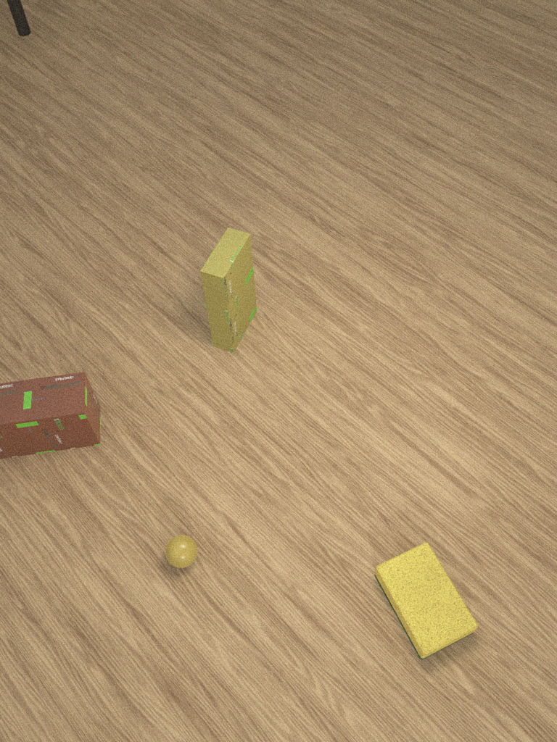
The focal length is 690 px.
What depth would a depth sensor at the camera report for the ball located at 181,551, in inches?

About 33.2 inches.

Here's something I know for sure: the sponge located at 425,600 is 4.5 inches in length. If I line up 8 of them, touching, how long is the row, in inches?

36 inches.

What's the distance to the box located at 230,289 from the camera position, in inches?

About 37.6 inches.

